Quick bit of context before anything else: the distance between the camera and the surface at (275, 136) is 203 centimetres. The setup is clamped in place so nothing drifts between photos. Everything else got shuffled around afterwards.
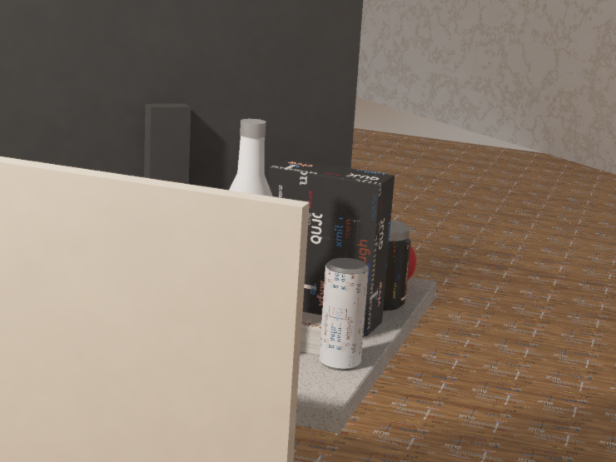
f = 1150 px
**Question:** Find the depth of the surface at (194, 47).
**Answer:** ~192 centimetres.

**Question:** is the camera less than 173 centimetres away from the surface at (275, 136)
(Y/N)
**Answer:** N.

